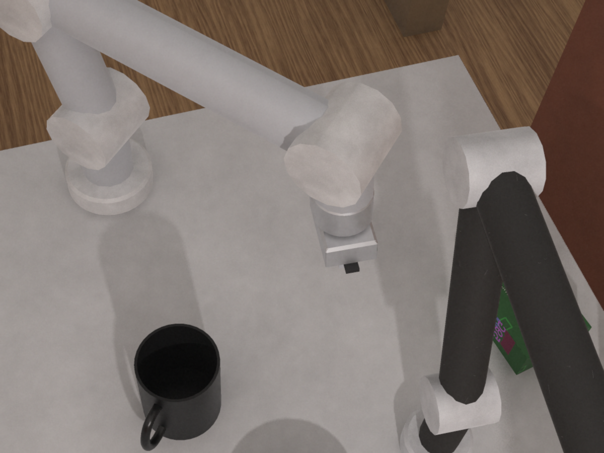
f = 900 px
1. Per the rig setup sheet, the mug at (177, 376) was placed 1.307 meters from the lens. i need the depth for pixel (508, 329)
Approx. 1.322 meters
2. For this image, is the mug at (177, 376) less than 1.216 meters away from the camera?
No
